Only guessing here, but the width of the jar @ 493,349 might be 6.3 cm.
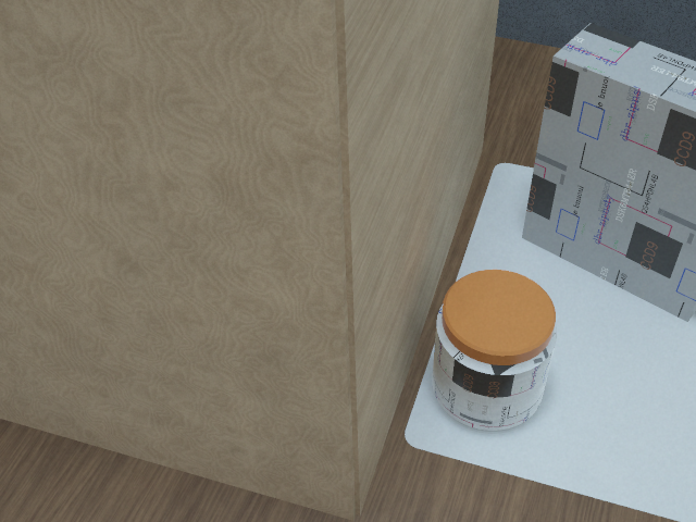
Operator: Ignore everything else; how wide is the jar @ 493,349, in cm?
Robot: 8.3 cm
